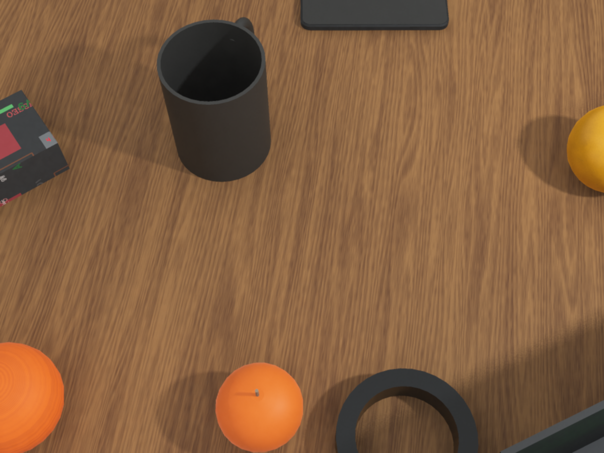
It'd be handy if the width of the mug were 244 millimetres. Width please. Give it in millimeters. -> 84
